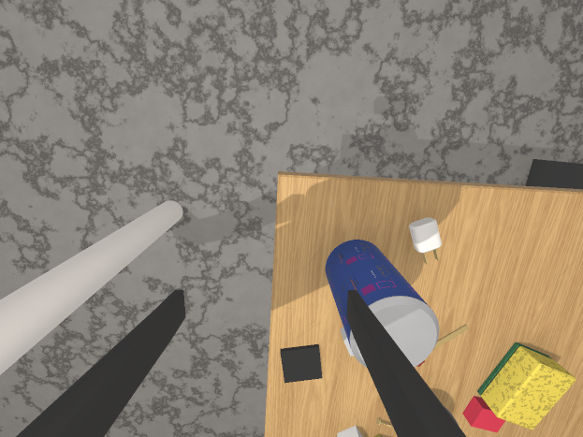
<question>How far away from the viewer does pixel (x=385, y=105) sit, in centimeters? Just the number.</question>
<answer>107.4</answer>
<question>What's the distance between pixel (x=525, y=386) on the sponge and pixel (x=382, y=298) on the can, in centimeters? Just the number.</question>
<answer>28.2</answer>
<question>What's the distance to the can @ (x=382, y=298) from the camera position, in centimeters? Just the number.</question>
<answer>20.2</answer>
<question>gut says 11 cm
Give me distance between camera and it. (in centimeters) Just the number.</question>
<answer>20.2</answer>
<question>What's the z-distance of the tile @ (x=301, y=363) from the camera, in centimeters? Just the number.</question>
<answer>35.2</answer>
